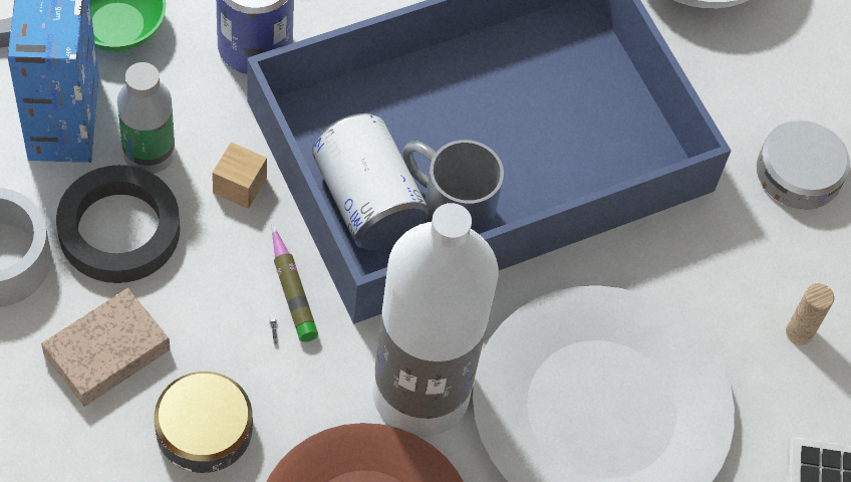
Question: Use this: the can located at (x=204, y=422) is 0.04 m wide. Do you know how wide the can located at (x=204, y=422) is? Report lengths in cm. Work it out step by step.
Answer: Real span ≈ 4.0 cm (as stated)
No estimate is needed, so the answer is 4.0 cm.
